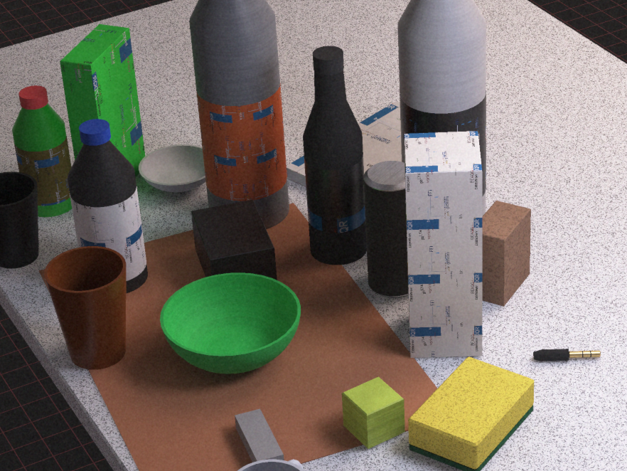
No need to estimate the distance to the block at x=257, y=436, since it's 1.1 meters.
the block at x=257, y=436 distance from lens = 1.1 meters
